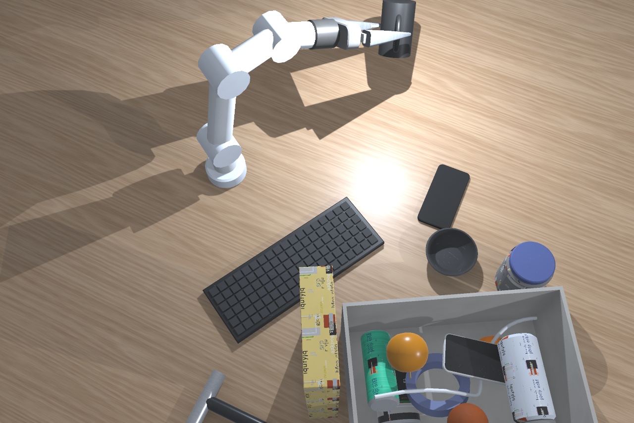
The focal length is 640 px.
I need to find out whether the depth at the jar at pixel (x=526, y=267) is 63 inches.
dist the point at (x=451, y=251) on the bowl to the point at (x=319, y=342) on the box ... 18.7 inches
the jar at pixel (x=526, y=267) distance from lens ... 45.9 inches
